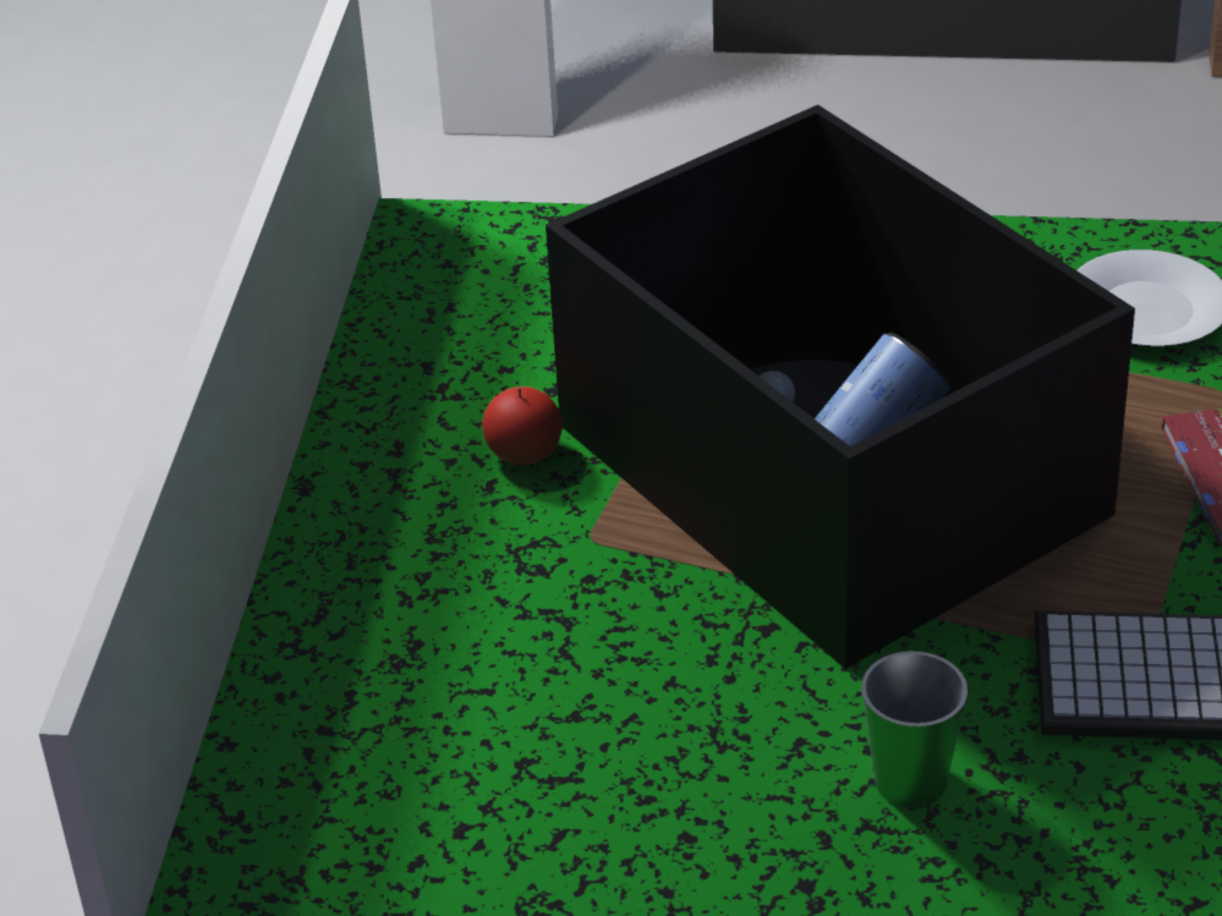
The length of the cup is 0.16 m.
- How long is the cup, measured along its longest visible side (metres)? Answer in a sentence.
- The answer is 0.16 meters.
